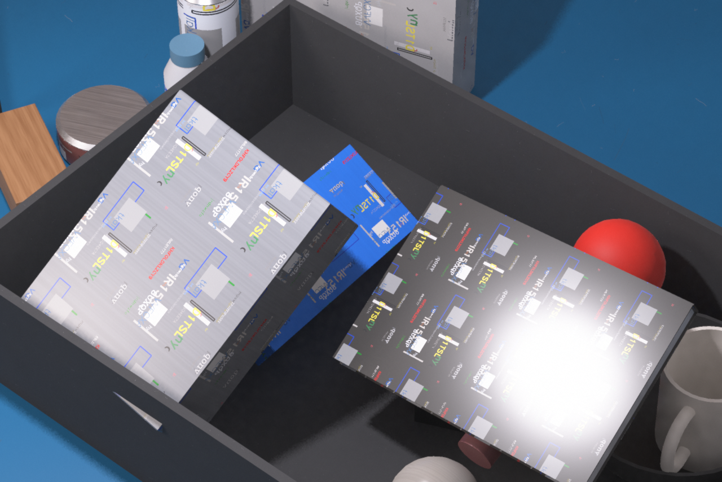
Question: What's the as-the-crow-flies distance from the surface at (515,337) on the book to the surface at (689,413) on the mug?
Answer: Around 0.14m

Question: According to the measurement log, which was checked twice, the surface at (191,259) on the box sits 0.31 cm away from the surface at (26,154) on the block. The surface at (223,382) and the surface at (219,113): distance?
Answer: Around 0.32m

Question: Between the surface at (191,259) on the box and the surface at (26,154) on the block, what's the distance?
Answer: Roughly 0.31m. The 0.31 cm figure must have the wrong number or unit.

